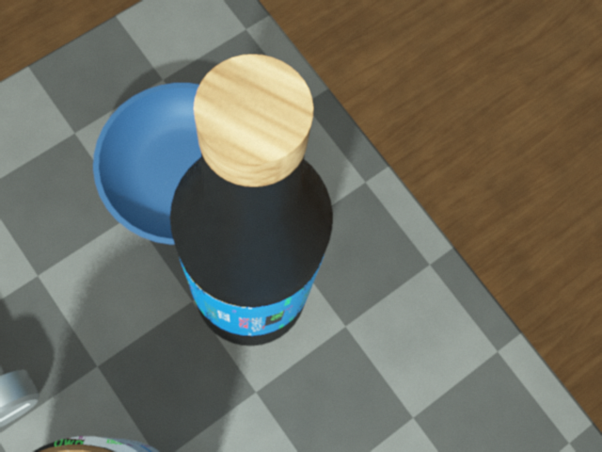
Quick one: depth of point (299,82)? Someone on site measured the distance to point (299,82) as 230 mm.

230 mm

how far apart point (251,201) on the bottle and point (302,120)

41 mm

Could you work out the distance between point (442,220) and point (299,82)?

1362 mm

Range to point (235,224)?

281 mm

